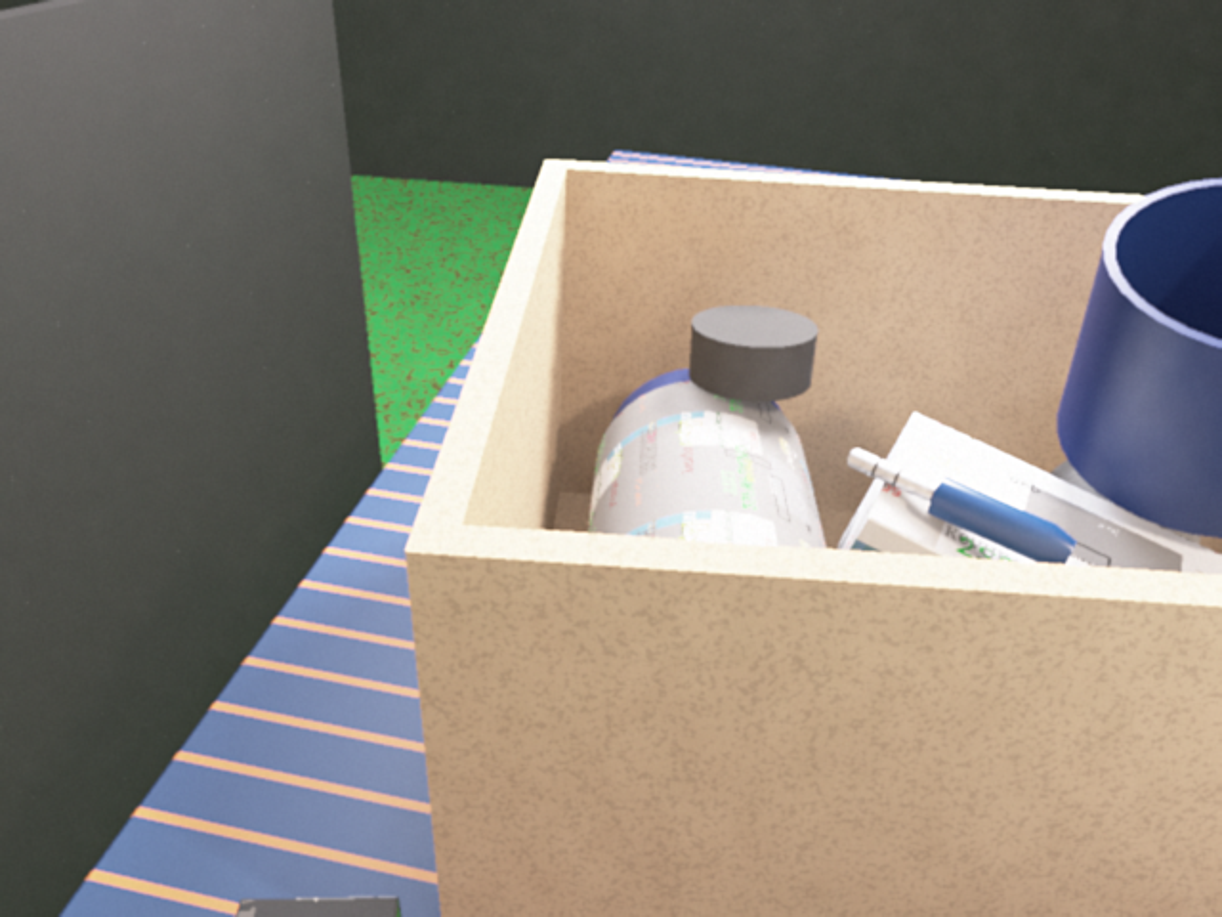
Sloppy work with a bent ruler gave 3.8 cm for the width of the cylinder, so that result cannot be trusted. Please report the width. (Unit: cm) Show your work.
Depth ≈ 35.4 cm
Opposite edges: (690, 353), (814, 353)
Apparent span = 814 − 690 = 124 px
Focal length ≈ 940 px
Actual span = depth × apparent span / focal length = 35.4 × 124 / 940 = 4.7 cm
